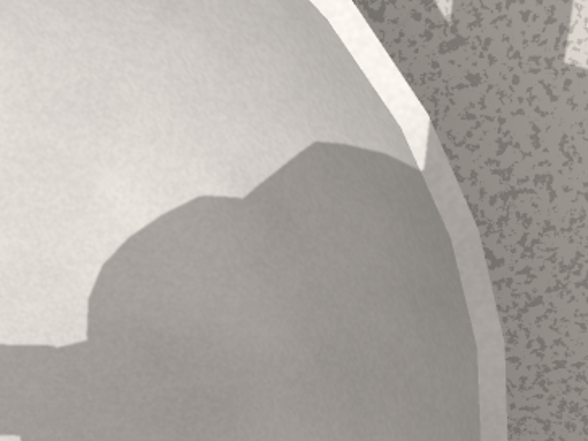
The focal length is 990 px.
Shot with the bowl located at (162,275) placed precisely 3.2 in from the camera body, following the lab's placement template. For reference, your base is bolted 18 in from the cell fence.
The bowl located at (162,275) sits 3.2 in from the camera.
